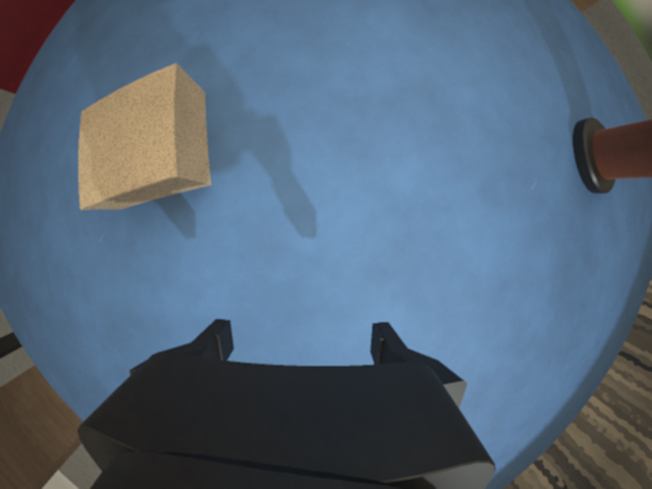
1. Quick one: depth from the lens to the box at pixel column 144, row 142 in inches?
4.8 inches
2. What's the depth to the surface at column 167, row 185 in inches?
5.6 inches
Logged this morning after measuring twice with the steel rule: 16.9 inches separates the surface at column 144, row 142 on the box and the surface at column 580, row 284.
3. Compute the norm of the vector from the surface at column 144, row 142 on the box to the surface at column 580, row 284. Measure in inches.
16.9 inches
